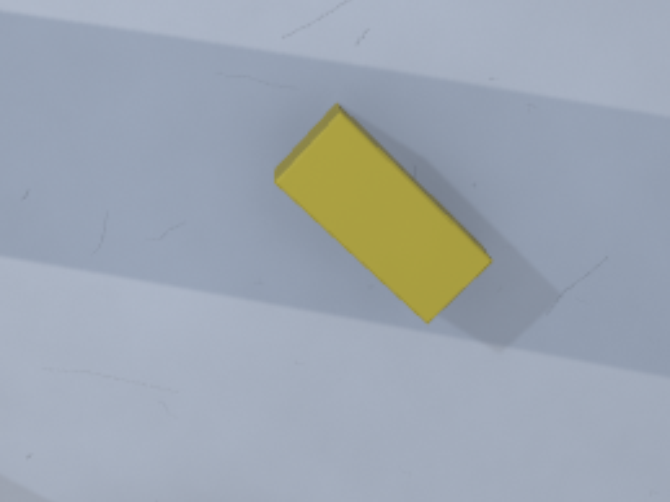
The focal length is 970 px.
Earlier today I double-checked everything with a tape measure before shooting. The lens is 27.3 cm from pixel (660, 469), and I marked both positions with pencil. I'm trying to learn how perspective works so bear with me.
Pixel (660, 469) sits 27.3 cm from the camera.
